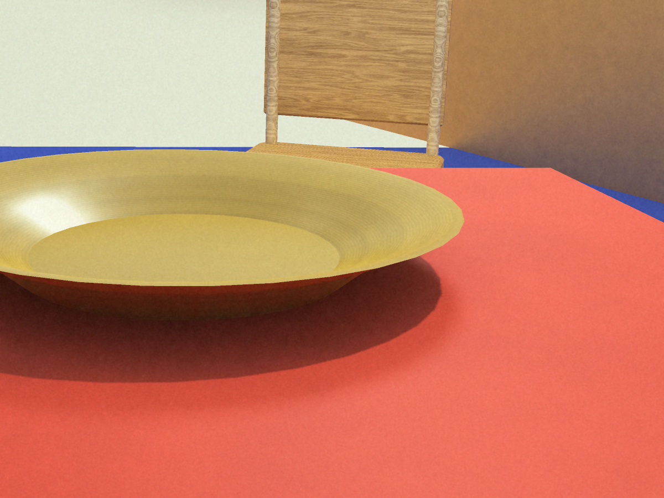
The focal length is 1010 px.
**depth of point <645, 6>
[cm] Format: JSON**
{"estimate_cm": 398.7}

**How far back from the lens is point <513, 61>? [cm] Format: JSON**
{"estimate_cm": 463.1}

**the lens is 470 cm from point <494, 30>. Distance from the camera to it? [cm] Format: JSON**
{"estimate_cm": 470}

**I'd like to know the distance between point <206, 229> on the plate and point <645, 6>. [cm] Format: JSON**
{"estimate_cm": 399.6}

